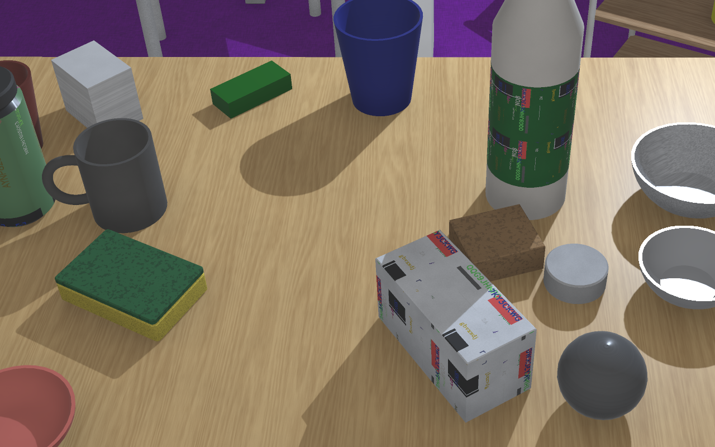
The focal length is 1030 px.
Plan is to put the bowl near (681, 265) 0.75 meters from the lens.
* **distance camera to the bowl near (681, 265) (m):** 0.9
